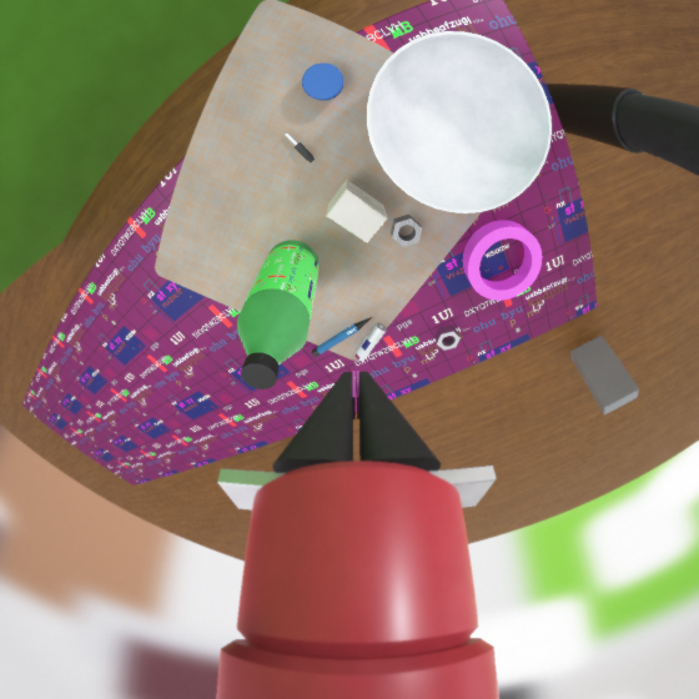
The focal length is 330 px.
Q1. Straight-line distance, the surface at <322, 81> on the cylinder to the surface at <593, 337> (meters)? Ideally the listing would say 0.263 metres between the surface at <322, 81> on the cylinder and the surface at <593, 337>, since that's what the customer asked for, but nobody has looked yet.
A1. 1.662 metres

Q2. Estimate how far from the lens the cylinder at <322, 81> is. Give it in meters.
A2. 0.242 metres

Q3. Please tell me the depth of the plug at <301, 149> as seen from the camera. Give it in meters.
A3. 0.303 metres

